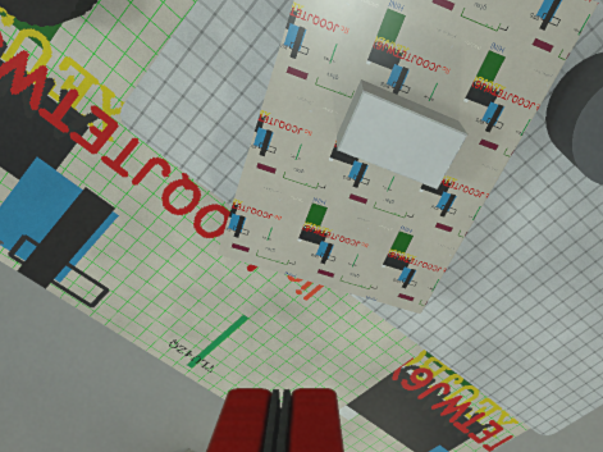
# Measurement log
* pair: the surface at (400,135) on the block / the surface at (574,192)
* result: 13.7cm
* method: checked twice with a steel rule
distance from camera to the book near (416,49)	25.3cm.
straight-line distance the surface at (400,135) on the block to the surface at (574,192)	13.7cm.
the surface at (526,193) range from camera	31.6cm.
